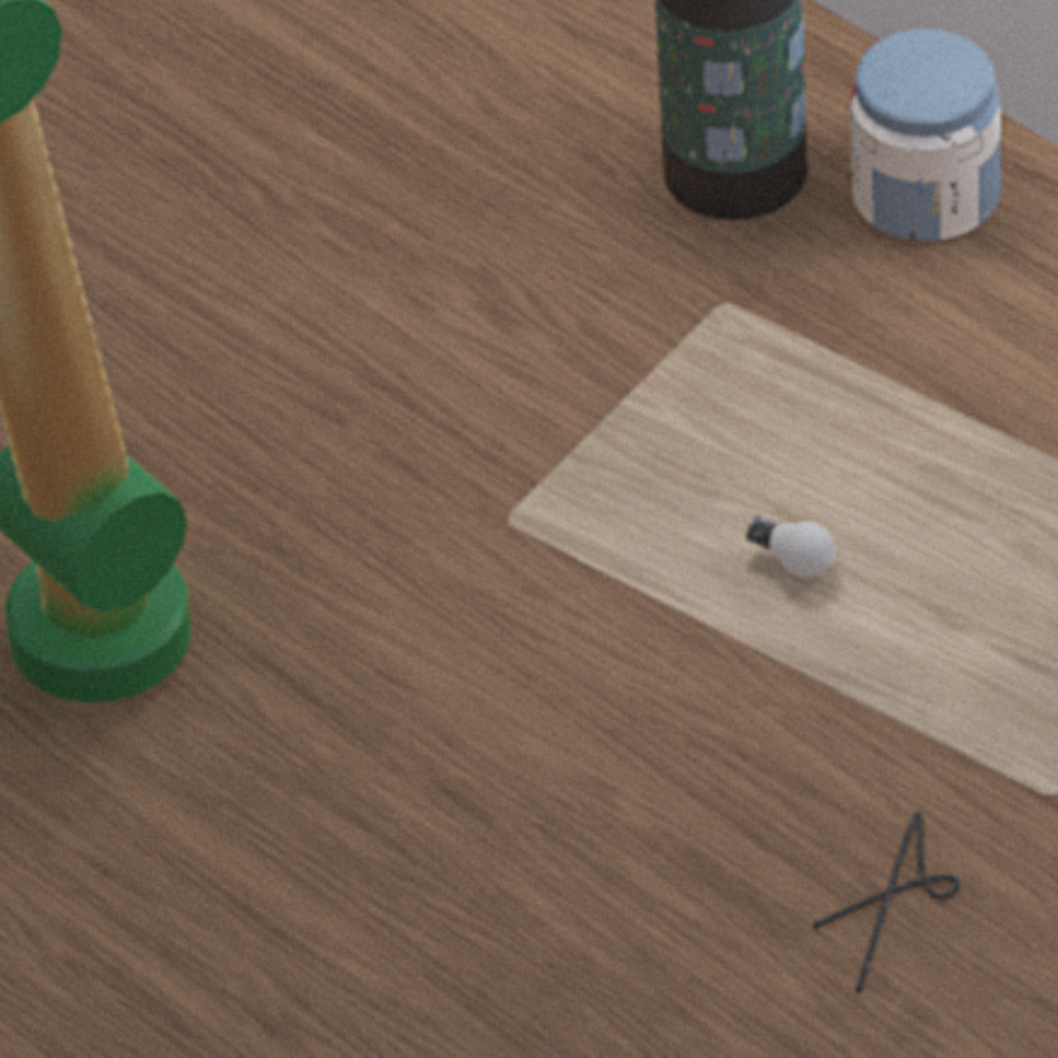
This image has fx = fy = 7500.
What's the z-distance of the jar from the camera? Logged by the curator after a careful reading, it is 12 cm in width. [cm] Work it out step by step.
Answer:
Actual size ≈ 12.0 cm (your figure)
Endpoints: (851, 135), (998, 135)
Size in the image = 998 - 851 = 147 px
Depth = focal length * actual size / size in the image = 7500 * 12.0 / 147 = 612.2 cm
